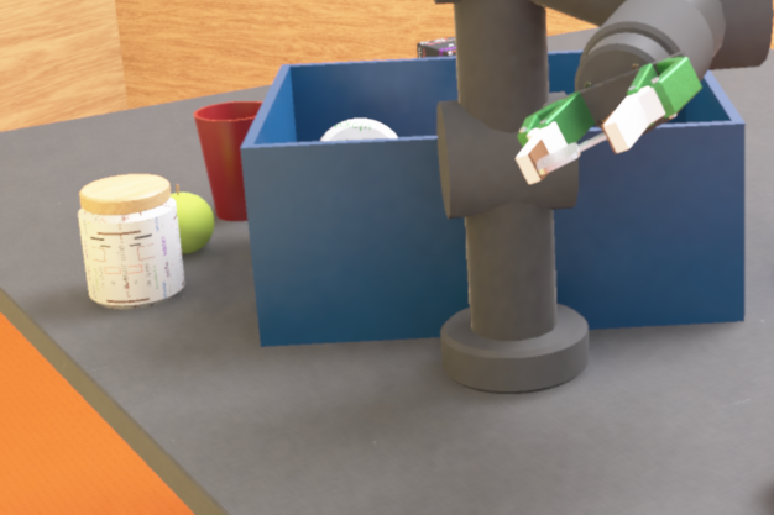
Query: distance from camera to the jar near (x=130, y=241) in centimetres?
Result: 136.9 centimetres
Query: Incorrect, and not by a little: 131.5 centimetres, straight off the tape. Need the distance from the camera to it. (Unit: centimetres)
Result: 131.5 centimetres
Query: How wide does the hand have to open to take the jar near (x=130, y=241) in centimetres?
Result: 7.8 centimetres
